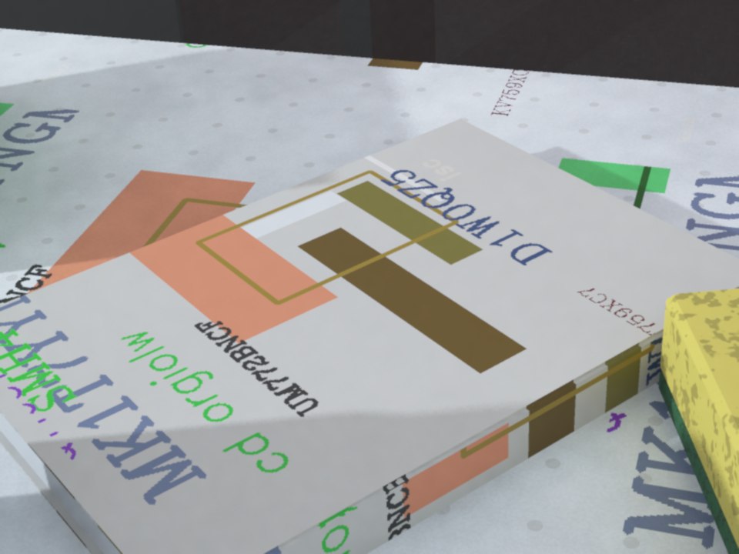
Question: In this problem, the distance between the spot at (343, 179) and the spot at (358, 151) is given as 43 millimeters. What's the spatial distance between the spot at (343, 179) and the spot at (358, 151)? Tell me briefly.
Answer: Measured in 3D, the distance from the spot at (343, 179) to the spot at (358, 151) is 43 millimeters.

